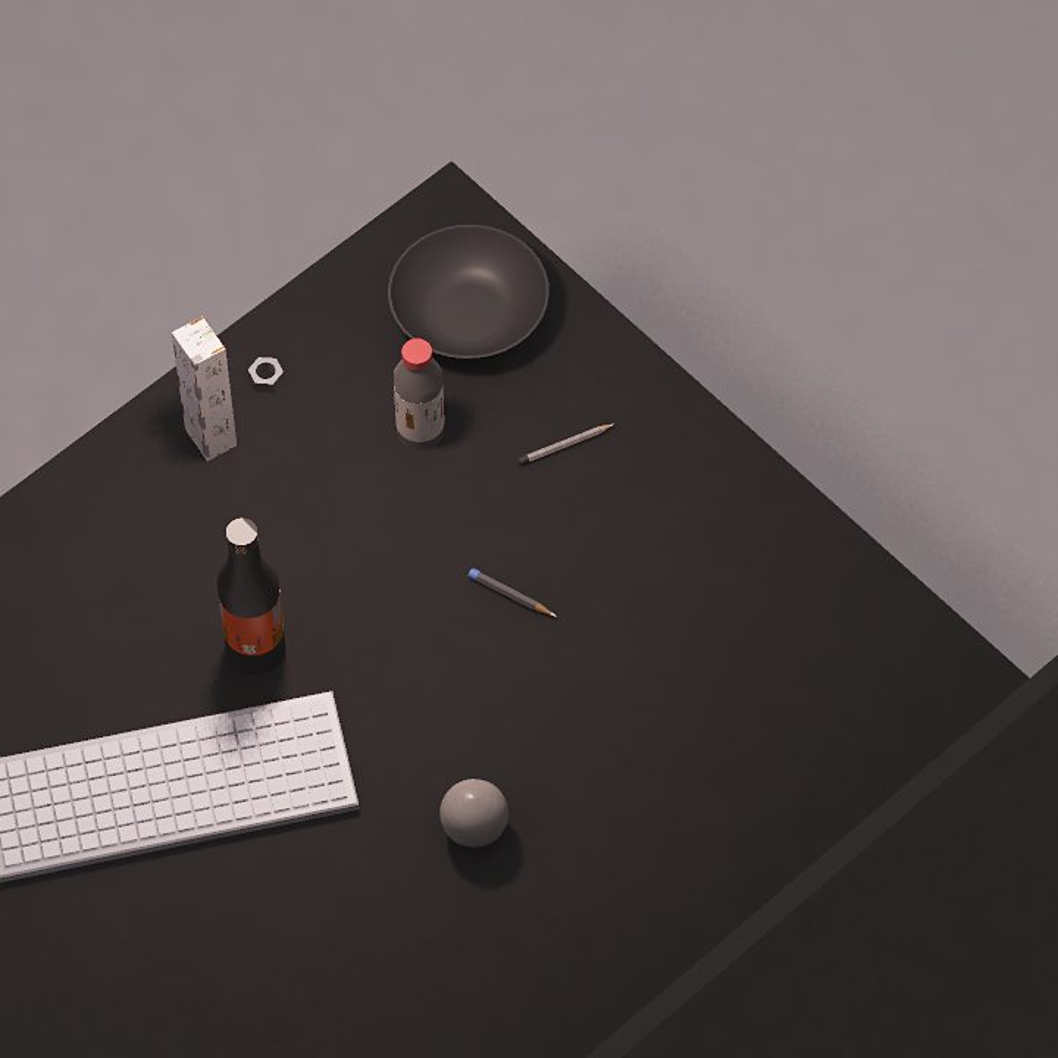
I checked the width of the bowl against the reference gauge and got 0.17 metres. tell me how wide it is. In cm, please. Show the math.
Real size ≈ 17.0 cm (your figure)
There's nothing to calculate: the width is 17.0 cm.
